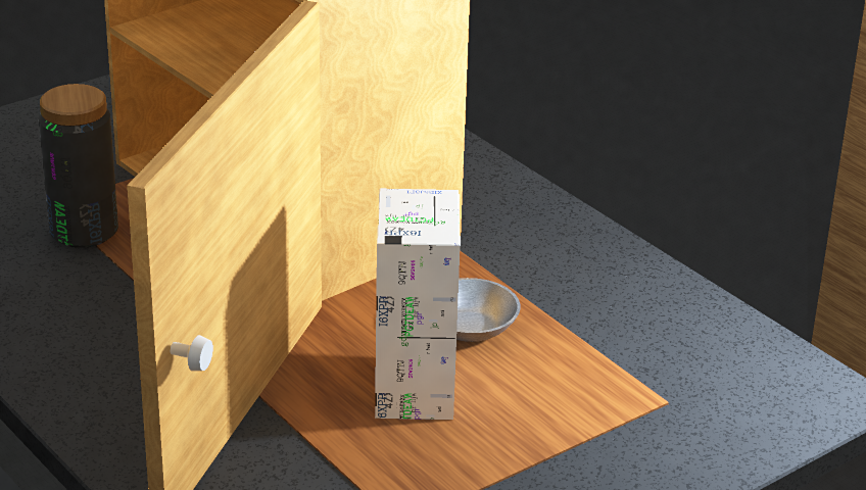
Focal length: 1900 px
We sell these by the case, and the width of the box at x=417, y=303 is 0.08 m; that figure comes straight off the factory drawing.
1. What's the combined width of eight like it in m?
0.64
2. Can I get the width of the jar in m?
0.08
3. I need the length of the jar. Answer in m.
0.19
